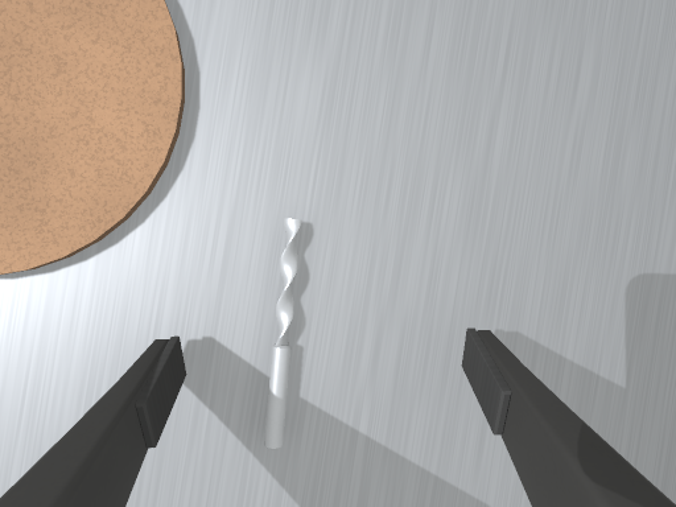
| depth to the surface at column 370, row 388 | 12 centimeters |
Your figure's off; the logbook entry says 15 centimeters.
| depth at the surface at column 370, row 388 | 15 centimeters |
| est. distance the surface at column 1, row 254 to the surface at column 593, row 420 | 21 centimeters |
